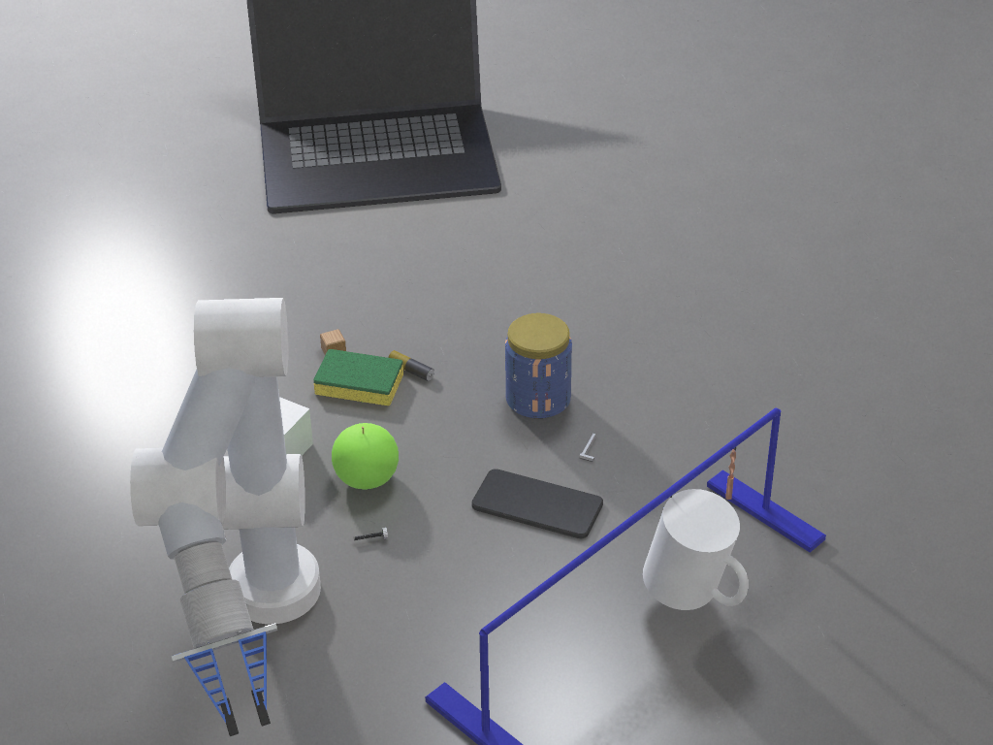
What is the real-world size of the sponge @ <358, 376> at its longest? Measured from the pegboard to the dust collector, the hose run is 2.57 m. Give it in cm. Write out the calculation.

Depth ≈ 239.1 cm
Endpoints: (319, 370), (399, 383)
Span in pixels = √((399 − 319)² + (383 − 370)²) = 81 px
Focal length ≈ 1830 px
Physical span = depth × span in pixels / focal length = 239.1 × 81 / 1830 = 10.6 cm
